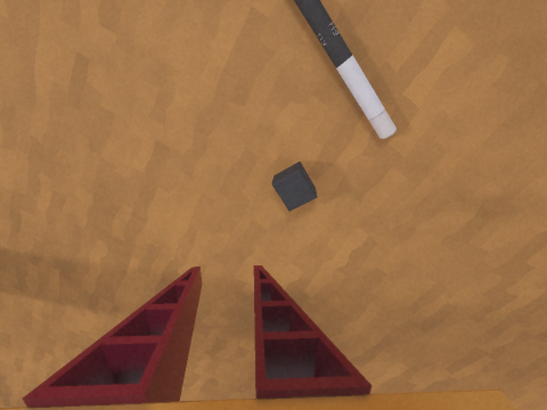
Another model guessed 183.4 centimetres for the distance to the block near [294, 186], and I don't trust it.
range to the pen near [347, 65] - 13.6 centimetres
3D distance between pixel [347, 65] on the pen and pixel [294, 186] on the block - 7 centimetres
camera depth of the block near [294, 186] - 15.8 centimetres
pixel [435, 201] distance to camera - 17.4 centimetres
